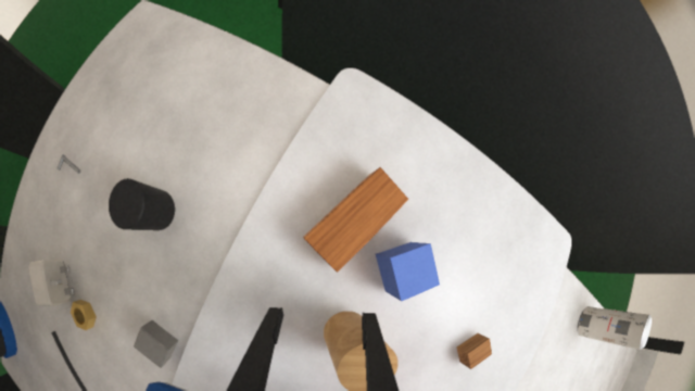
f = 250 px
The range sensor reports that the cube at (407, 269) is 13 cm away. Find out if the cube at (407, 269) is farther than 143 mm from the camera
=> No.
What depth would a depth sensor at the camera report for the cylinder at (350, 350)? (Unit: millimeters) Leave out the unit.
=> 96
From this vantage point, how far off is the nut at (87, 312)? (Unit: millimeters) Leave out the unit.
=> 97
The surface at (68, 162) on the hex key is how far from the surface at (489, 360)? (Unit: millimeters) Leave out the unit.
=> 377
